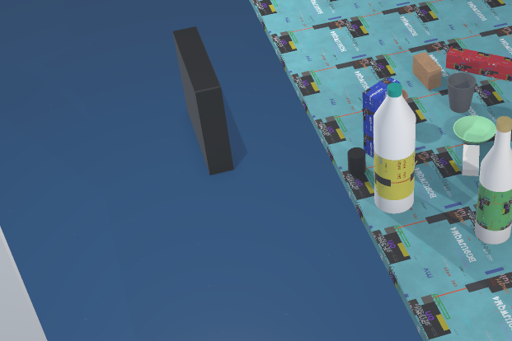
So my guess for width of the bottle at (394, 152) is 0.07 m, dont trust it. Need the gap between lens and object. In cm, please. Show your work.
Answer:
Actual span ≈ 8.6 cm
Edge pixels: (373, 147), (415, 147)
Span in the image = 415 - 373 = 42 px
Focal length ≈ 900 px
Depth = focal length × actual span / span in the image = 900 × 8.6 / 42 = 184.3 cm
